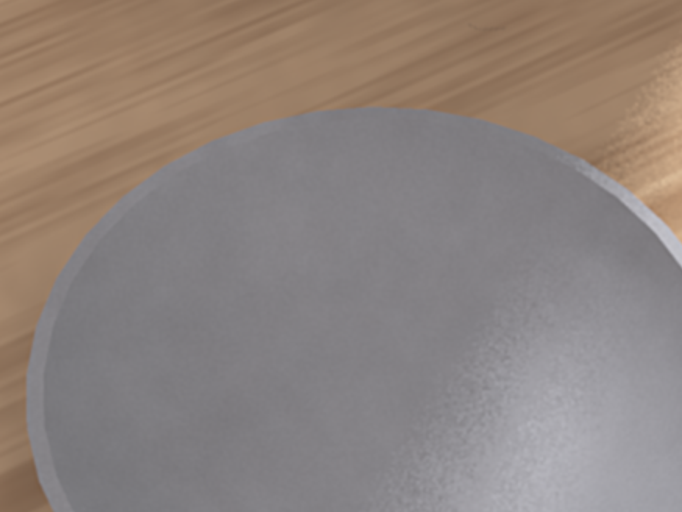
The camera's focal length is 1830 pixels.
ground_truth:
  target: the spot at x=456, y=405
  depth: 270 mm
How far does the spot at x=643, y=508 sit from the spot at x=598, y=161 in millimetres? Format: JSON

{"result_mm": 73}

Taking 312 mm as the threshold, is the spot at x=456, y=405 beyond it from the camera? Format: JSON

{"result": false}

